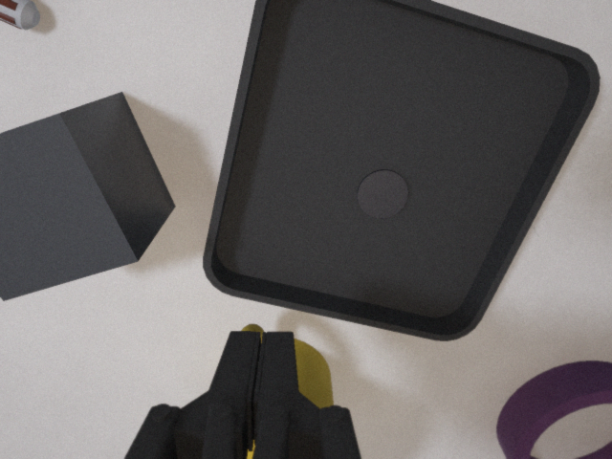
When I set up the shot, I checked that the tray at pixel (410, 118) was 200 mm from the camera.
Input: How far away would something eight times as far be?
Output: 1600 mm
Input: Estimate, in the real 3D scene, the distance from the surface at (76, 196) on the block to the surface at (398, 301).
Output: 164 mm
